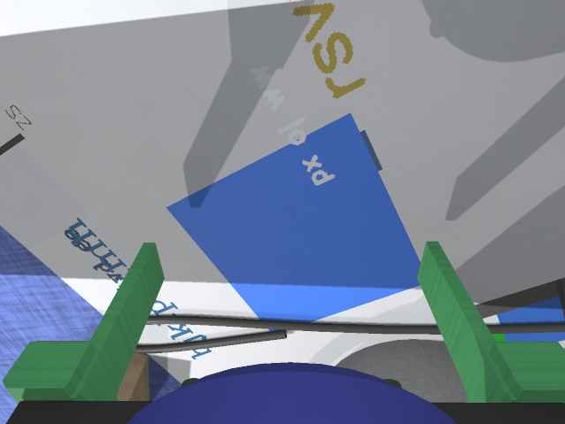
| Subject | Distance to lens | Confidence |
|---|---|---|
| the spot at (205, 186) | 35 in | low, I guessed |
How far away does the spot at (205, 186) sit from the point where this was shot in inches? 5
